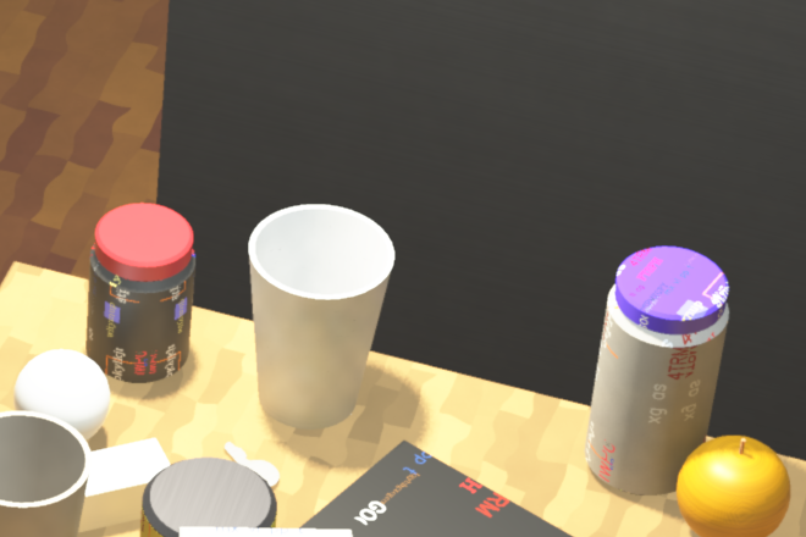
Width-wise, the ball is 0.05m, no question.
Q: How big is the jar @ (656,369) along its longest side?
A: 0.14m
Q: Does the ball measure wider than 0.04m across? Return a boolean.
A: true
